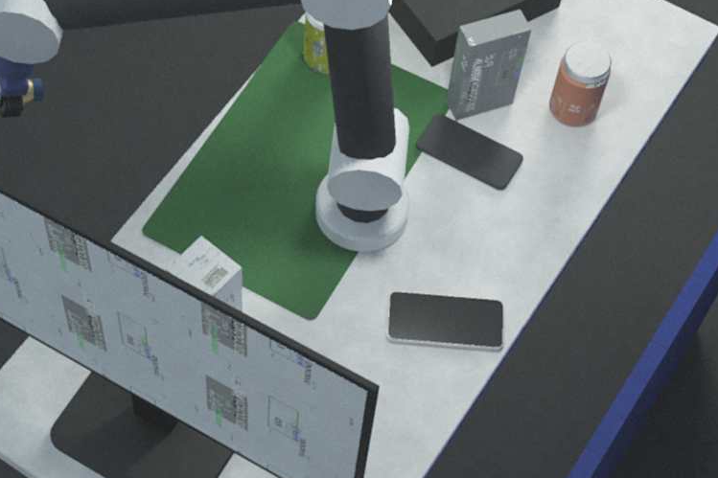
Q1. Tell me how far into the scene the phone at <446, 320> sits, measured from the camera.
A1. 6.6 feet

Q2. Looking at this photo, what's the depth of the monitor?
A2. 5.6 feet

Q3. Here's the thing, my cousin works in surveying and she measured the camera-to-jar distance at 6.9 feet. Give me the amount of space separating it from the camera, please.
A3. 6.9 feet

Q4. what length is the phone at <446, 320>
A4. 0.5 feet

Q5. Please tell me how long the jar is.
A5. 0.4 feet

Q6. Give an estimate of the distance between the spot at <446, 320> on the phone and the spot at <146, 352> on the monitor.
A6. 1.6 feet

